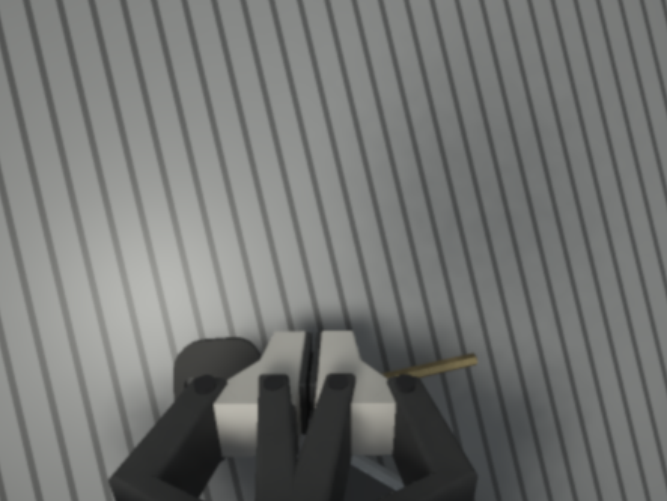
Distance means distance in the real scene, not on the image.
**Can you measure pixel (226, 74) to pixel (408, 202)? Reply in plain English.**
Straight-line distance, pixel (226, 74) to pixel (408, 202): 68mm.

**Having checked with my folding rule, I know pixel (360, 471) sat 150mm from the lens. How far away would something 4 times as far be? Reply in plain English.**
That would be 600mm.

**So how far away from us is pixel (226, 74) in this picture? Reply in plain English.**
Along the camera's viewing axis, pixel (226, 74) is 155mm out.

